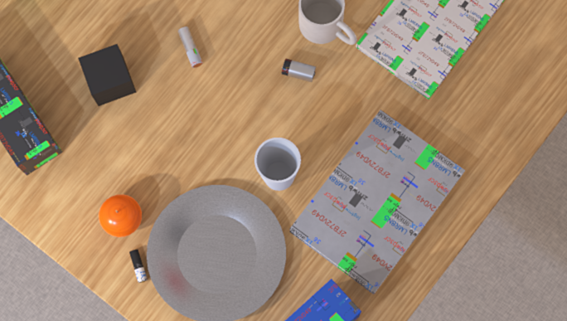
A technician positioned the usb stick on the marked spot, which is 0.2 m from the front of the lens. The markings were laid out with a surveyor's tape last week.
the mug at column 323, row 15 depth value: 1.9 m
